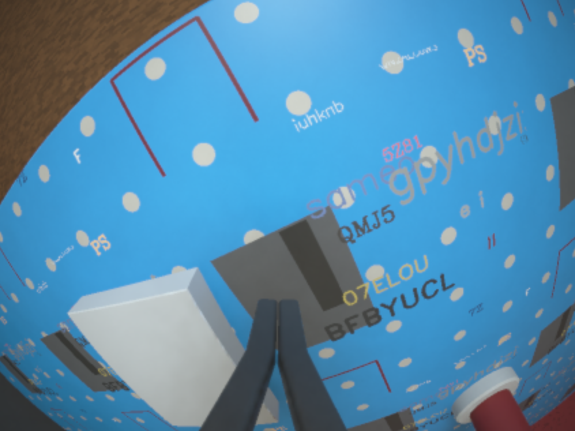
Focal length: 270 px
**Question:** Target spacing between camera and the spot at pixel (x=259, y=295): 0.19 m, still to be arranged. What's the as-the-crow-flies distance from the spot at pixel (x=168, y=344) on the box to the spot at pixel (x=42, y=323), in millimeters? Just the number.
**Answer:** 164

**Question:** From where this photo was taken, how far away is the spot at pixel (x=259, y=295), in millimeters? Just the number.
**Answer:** 151

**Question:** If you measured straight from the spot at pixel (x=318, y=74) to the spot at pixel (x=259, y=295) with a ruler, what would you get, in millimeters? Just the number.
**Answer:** 120

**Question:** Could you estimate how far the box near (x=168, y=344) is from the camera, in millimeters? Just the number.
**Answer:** 139

